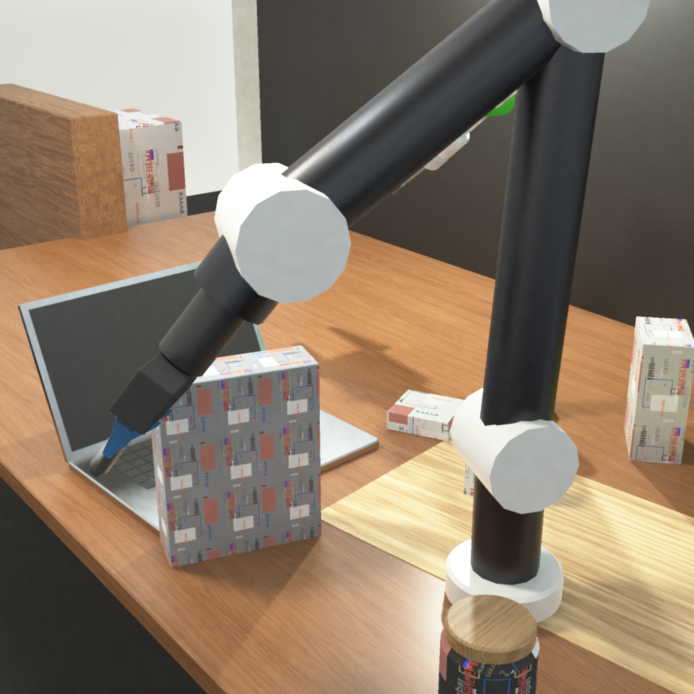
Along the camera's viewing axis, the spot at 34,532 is 256cm out.
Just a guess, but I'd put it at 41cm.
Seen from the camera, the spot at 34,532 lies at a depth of 256cm.
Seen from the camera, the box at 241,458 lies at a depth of 107cm.
